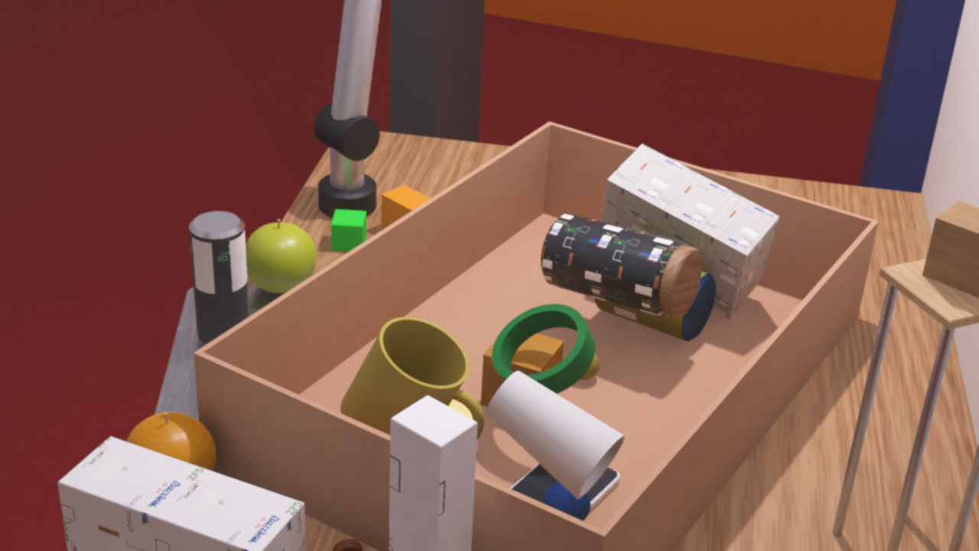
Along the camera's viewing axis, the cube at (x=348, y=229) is 156.9 cm out.
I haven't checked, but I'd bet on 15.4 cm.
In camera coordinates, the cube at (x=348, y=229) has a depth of 156.9 cm.
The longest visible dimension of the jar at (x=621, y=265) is 16.1 cm.
